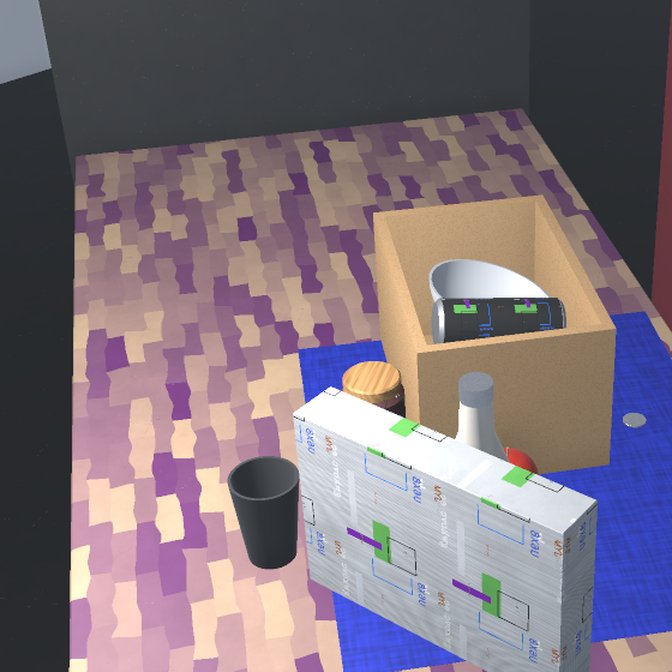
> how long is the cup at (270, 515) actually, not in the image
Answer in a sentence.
It measures roughly 107 millimetres.
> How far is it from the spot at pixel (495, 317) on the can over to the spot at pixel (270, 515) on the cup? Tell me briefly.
Around 310 millimetres.
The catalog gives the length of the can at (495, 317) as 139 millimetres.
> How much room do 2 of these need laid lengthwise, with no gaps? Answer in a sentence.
Going by the figure you gave, it's 278 millimetres.
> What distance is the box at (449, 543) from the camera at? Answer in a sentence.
The camera is 1153 millimetres from the box at (449, 543).
